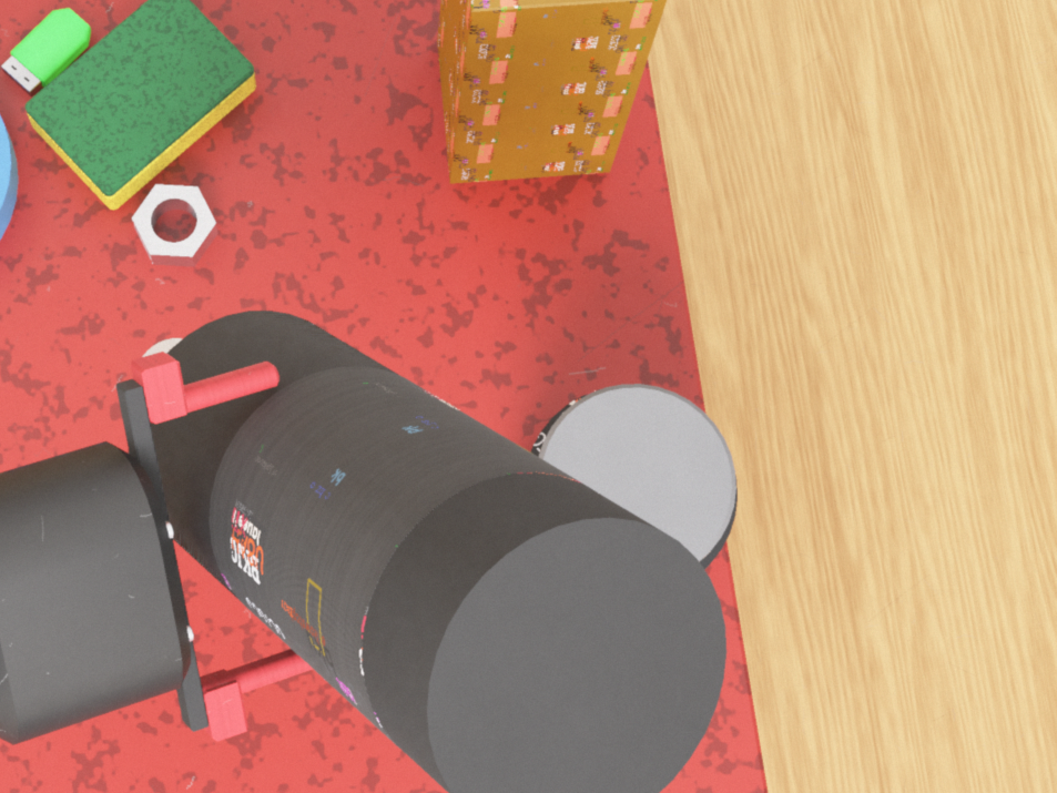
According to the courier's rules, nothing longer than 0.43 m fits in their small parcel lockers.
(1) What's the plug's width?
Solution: approximately 0.023 m
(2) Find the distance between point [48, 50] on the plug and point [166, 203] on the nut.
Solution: approximately 0.091 m
